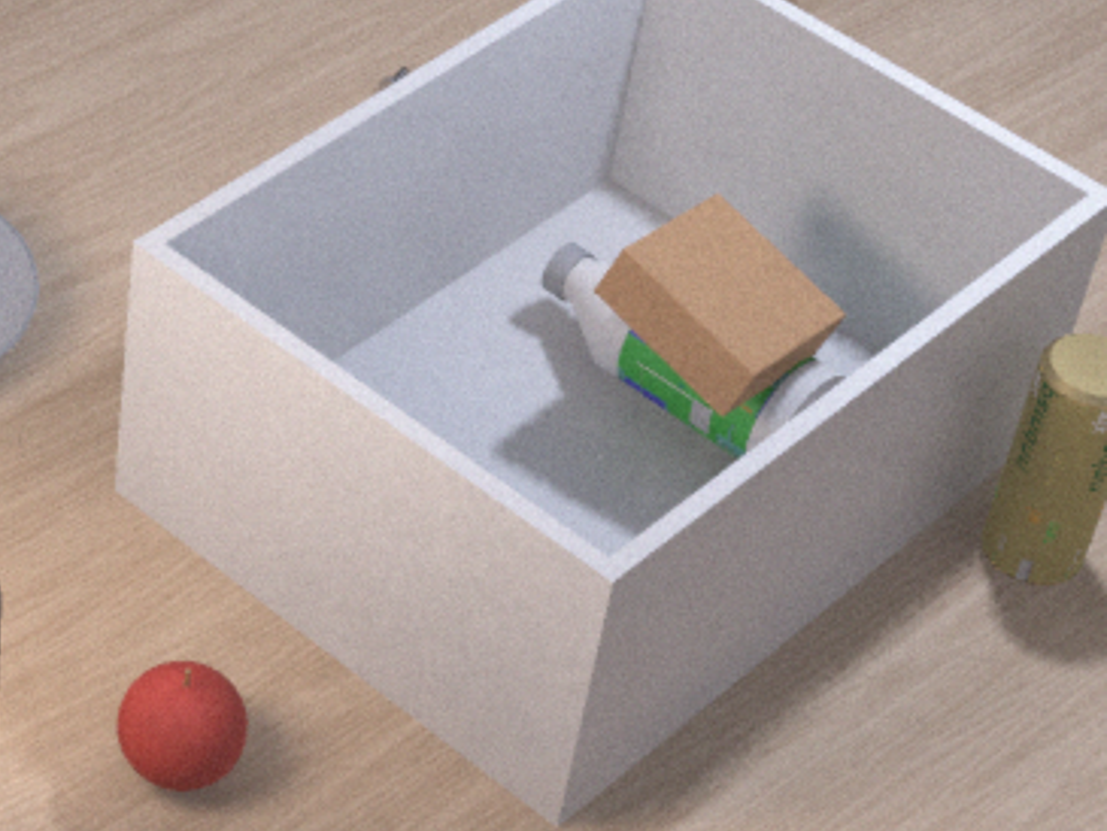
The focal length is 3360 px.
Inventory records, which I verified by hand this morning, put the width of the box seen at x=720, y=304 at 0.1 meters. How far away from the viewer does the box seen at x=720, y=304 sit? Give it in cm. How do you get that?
Actual span = 10.0 cm (your figure)
Endpoints: (646, 234), (787, 368)
Apparent span = √((787 - 646)² + (368 - 234)²) = 195 px
Depth = focal length · actual span / apparent span = 3360 · 10.0 / 195 = 172.3 cm
